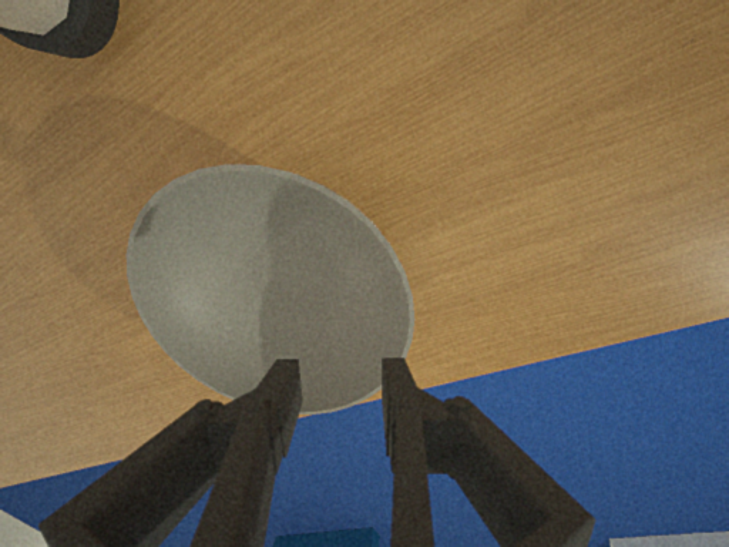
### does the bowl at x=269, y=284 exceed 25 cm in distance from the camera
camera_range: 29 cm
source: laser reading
Yes.

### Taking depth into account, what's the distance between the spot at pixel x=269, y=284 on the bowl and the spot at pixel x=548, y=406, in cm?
190

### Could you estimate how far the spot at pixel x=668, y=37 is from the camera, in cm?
18

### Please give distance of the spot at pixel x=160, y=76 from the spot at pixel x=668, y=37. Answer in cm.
36

